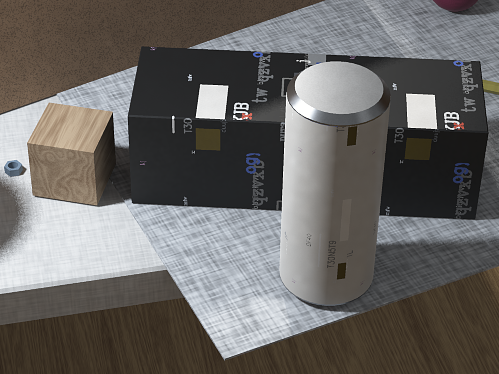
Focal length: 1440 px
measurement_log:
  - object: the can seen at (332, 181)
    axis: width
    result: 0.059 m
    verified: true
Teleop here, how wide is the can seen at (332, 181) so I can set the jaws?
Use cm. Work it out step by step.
Real size = 5.9 cm (your figure)
So the width is 5.9 cm.
